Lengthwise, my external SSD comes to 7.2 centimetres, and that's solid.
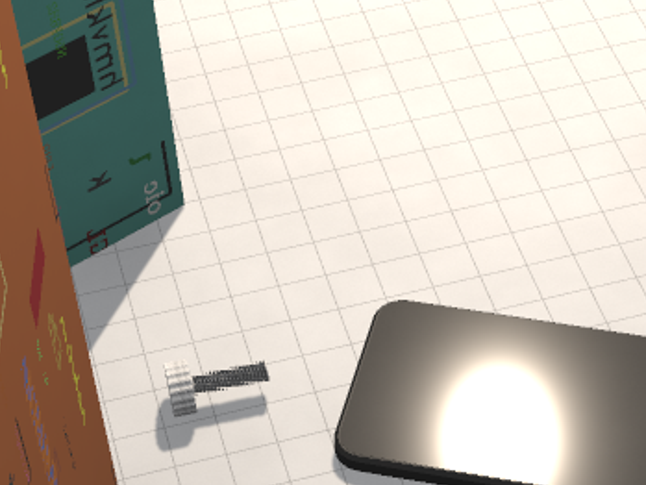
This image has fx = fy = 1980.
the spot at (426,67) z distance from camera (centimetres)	81.8
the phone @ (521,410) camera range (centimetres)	67.6
